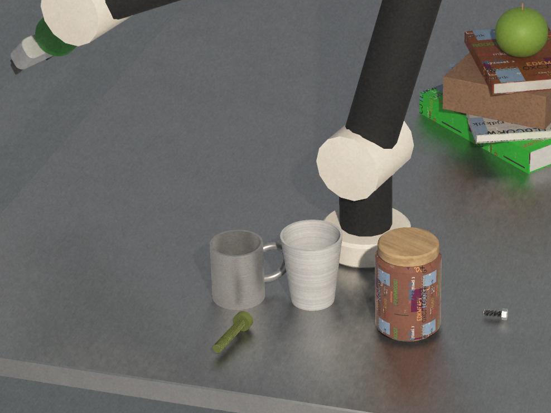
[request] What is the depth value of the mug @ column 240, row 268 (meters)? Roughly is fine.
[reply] approx. 2.4m
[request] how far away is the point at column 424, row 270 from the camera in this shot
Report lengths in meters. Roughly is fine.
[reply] approx. 2.3m
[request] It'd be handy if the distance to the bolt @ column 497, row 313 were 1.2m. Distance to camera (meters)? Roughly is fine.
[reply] approx. 2.4m
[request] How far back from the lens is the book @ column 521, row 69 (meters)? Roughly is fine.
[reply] approx. 2.7m
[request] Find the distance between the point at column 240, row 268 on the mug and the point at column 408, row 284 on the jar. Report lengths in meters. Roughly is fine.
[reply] approx. 0.2m
